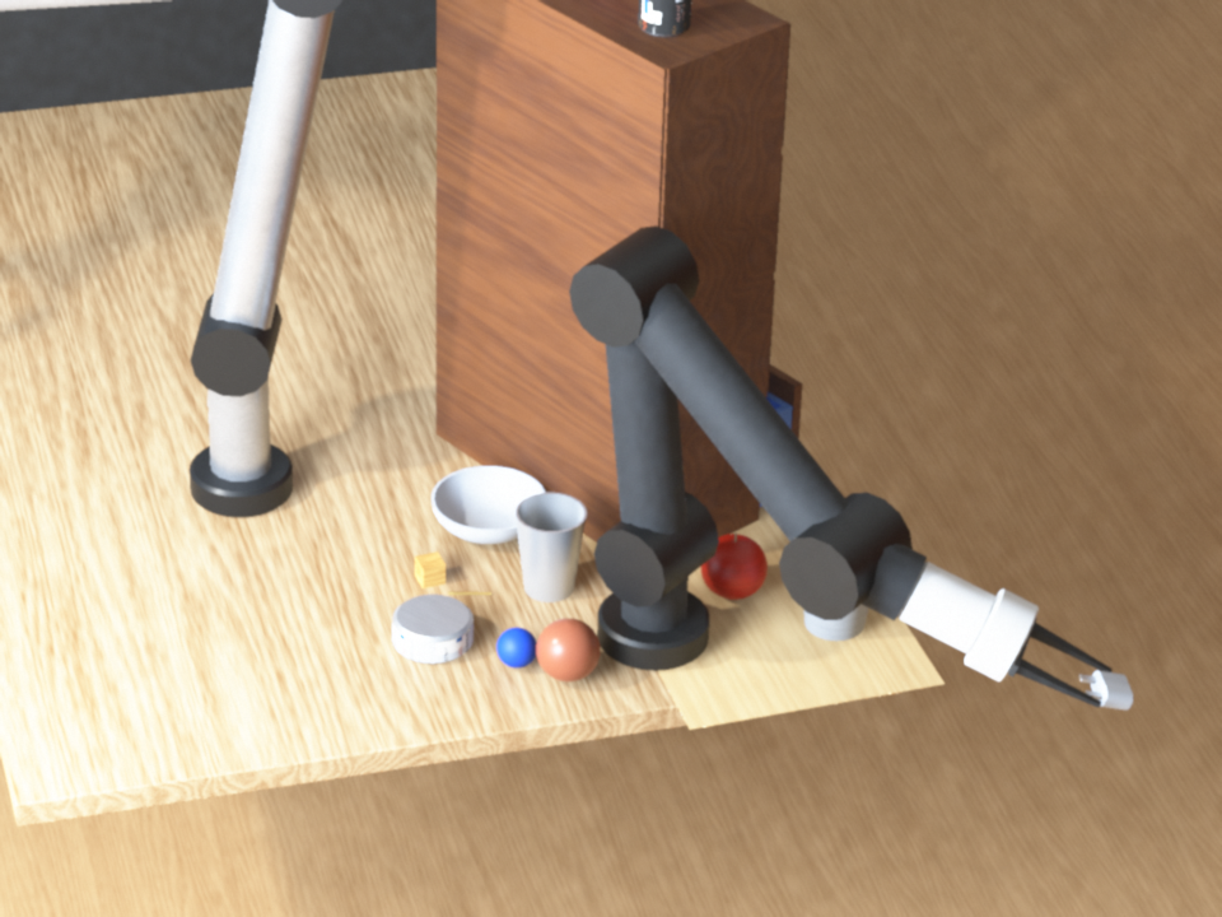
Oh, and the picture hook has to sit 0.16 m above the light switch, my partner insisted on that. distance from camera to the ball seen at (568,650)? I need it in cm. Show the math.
Real size ≈ 6.6 cm
Edges: (536, 649), (600, 649)
Apparent size = 600 − 536 = 64 px
Focal length ≈ 3650 px
Distance from the camera = focal length × real size ÷ apparent size = 3650 × 6.6 ÷ 64 = 376.4 cm
